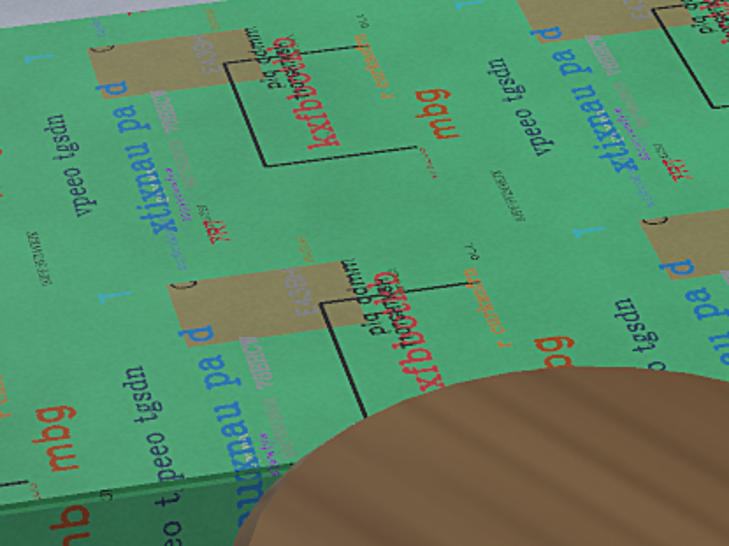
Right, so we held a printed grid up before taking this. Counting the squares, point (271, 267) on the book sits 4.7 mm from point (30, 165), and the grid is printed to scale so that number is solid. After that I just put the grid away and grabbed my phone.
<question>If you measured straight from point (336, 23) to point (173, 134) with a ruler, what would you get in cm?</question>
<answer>Close to 4.2 cm.</answer>
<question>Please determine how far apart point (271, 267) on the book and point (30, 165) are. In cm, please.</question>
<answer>I think there's been a mix-up: it looks like 4.7 cm, not 4.7 mm.</answer>
